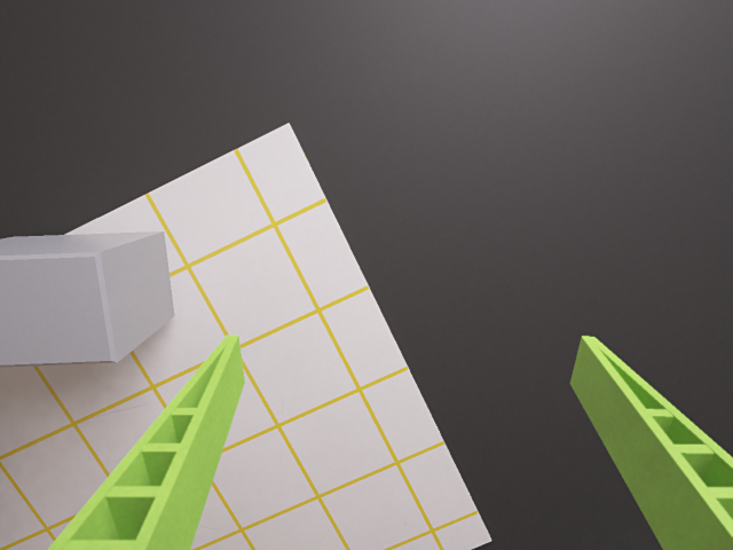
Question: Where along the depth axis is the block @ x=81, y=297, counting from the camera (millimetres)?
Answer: 181

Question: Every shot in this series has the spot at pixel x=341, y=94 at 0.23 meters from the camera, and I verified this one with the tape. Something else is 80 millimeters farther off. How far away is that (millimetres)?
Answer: 310

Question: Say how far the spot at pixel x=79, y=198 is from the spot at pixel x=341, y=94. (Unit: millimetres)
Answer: 139

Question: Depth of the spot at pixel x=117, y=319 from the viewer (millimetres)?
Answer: 189

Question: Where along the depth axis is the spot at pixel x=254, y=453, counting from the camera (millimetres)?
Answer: 267

